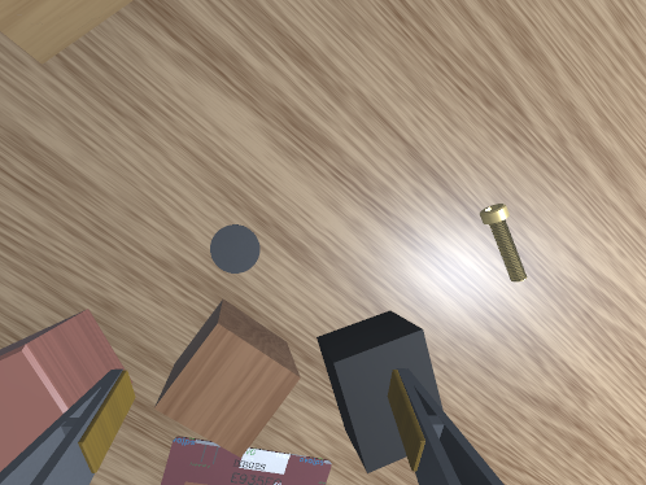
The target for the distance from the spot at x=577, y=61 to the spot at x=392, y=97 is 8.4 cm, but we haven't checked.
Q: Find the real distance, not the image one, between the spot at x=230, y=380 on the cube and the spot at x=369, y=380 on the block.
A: 6 cm
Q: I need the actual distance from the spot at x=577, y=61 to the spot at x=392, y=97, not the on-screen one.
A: 10.9 cm
